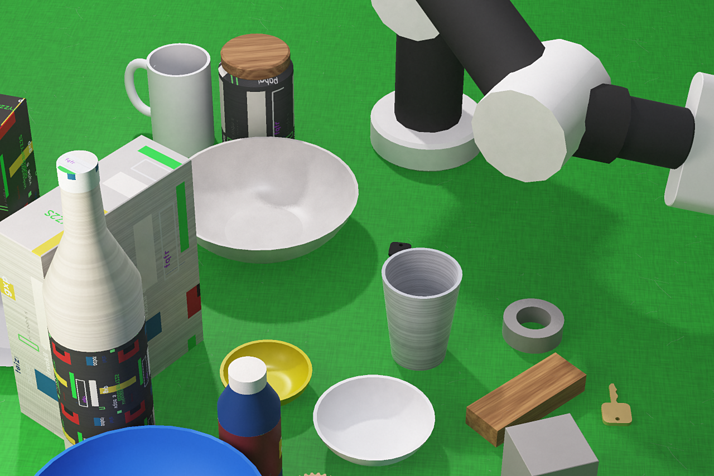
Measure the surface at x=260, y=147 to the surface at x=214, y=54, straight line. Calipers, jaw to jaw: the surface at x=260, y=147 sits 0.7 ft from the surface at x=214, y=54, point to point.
0.7 ft
